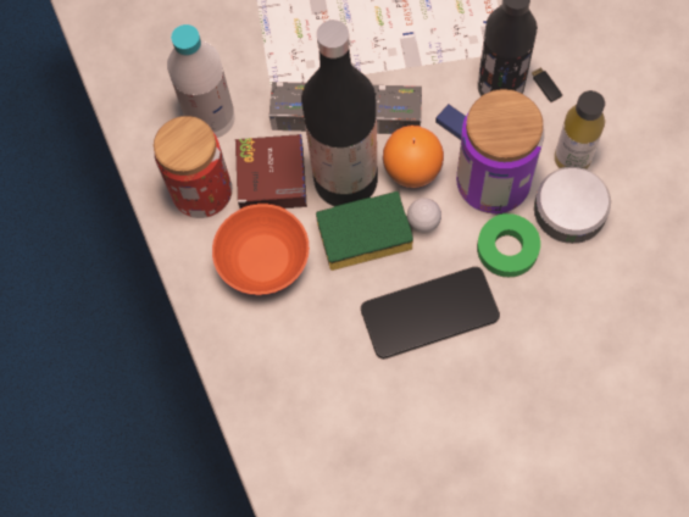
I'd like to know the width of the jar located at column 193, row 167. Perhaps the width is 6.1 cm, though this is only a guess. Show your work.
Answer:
Depth ~ 116.3 cm
Opposite edges: (163, 177), (222, 157)
Size in pixels = sqrt((222 - 163)**2 + (177 - 157)**2) = 62 px
Focal length ~ 1080 px
Actual size = depth * size in pixels / focal length = 116.3 * 62 / 1080 = 6.7 cm
